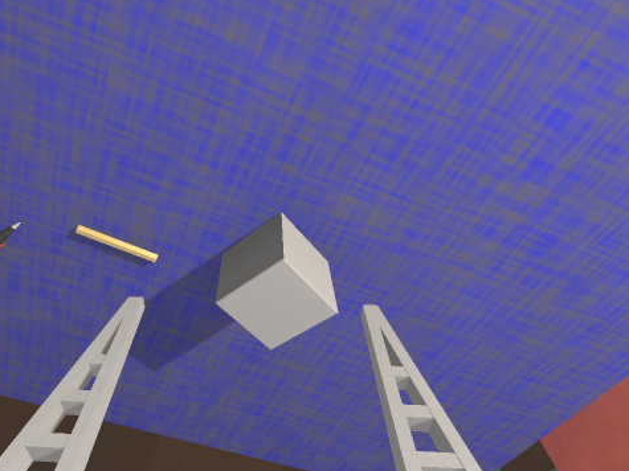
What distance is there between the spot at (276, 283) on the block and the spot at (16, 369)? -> 25.2 cm
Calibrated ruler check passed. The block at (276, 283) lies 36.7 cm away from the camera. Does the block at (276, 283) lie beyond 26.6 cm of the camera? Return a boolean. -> True
